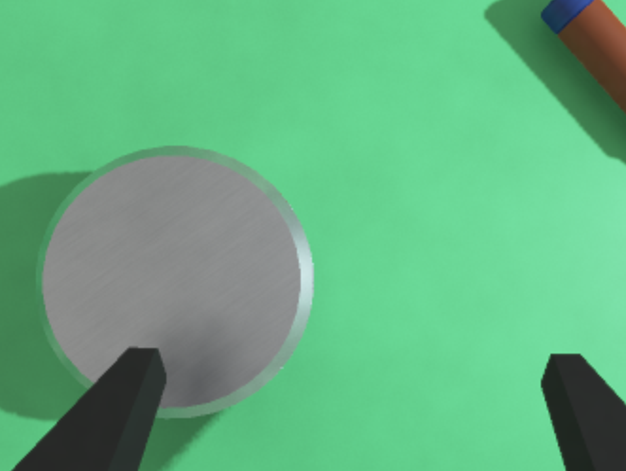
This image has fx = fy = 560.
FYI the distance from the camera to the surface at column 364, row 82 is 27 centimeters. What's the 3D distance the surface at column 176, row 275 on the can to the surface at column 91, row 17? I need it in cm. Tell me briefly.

Straight line: 13.7 centimeters.

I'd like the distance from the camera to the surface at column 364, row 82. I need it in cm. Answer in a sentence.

You said it's 27 centimeters.

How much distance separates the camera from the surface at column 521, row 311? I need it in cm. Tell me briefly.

Depth: 25.9 centimeters.

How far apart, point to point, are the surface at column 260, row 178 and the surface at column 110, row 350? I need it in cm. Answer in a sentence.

I get 8.7 centimeters.

